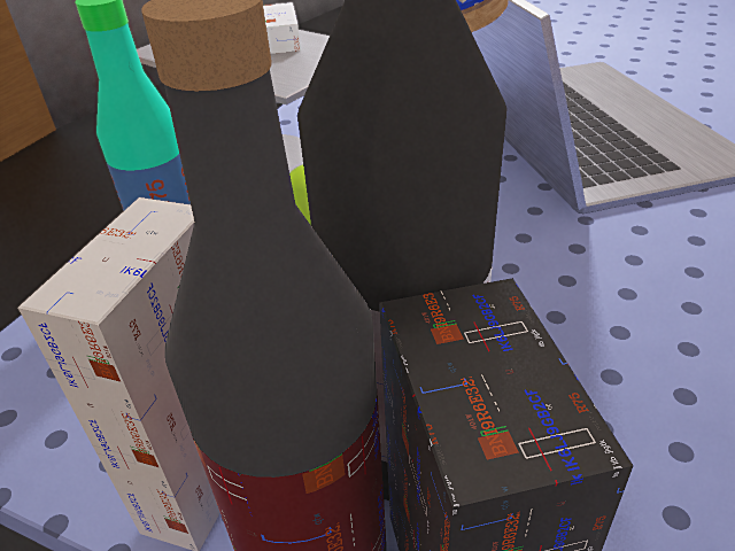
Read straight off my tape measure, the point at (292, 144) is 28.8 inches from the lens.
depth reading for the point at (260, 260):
7.4 inches
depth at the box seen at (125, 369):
10.5 inches
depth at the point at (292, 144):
28.8 inches
